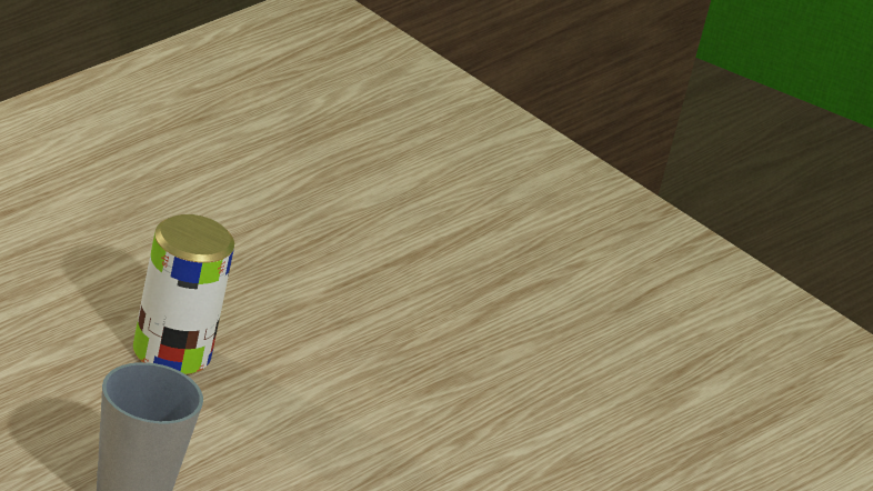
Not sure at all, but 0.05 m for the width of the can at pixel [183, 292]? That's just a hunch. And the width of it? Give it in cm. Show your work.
Depth ≈ 367.2 cm
Opposite edges: (144, 285), (223, 301)
Size in pixels = √((223 - 144)² + (301 - 285)²) = 81 px
Focal length ≈ 4500 px
Actual size = depth · size in pixels / focal length = 367.2 · 81 / 4500 = 6.6 cm
